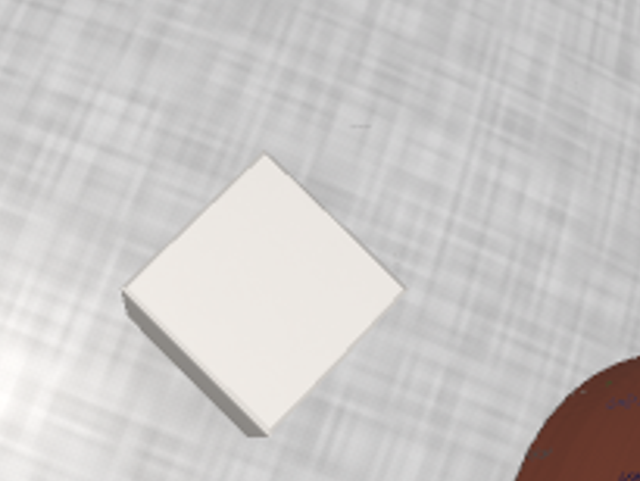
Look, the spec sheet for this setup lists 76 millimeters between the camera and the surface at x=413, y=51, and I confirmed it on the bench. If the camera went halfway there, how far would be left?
38 millimeters

